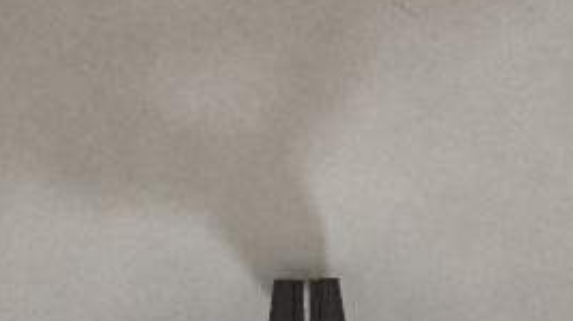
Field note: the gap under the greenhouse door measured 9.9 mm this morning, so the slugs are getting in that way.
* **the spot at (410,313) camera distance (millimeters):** 162
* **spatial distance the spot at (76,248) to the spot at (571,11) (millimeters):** 100
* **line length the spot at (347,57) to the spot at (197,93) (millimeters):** 27
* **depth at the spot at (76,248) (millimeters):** 133
